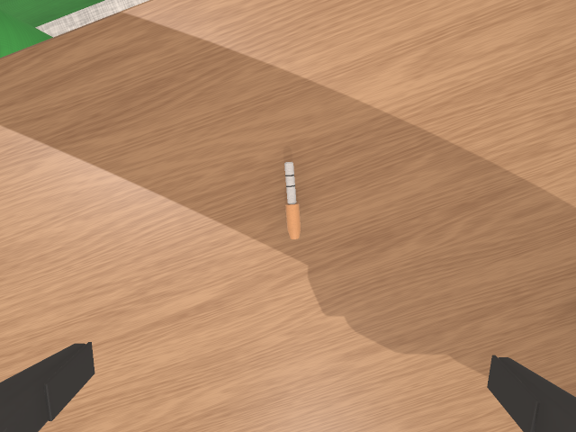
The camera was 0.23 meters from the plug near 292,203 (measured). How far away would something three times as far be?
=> 0.69 meters
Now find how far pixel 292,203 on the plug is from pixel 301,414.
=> 0.17 meters
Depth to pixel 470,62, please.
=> 0.22 meters
